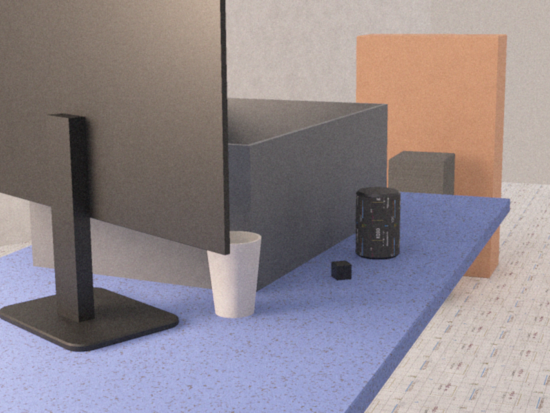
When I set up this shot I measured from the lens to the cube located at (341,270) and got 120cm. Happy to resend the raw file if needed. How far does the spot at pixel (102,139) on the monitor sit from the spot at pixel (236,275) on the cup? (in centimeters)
roughly 19.9cm
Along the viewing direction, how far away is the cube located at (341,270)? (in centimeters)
120cm
